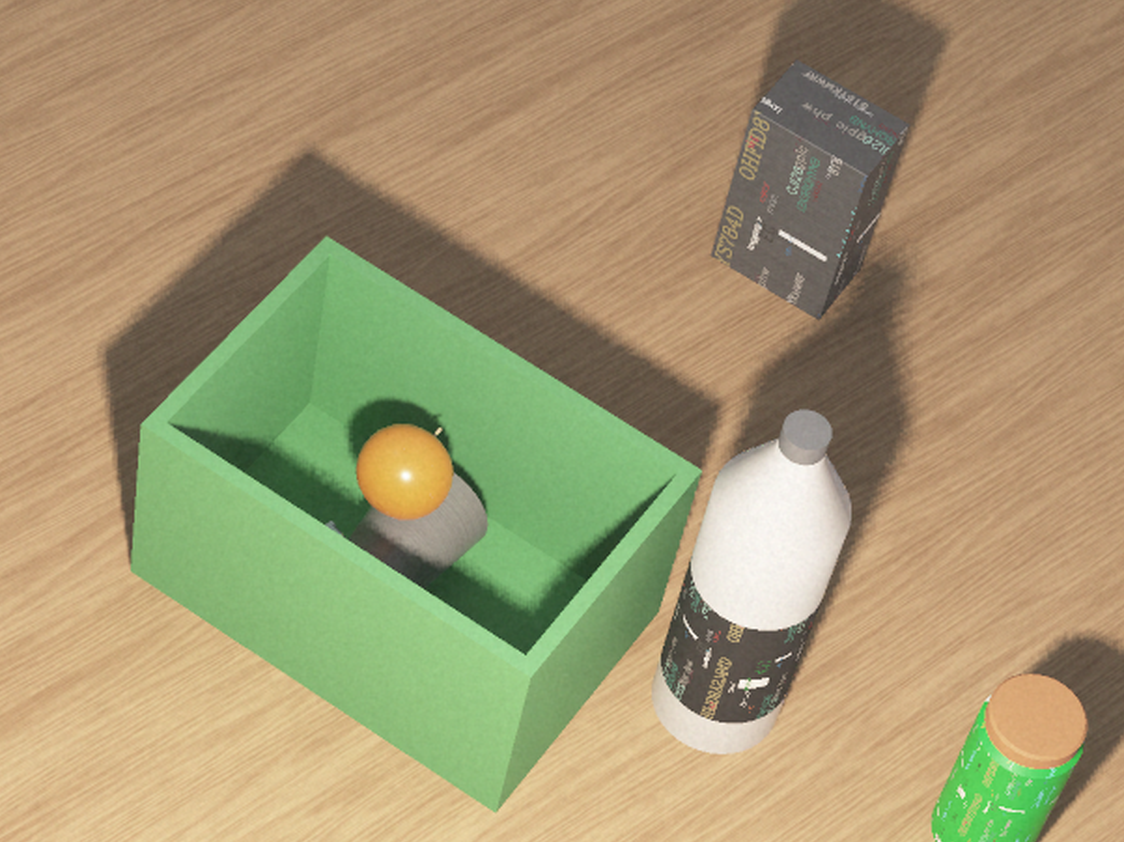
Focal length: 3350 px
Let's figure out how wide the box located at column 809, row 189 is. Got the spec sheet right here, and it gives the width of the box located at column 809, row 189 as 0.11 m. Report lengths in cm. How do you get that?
Actual size ≈ 11.0 cm (your figure)
So the width is 11.0 cm.
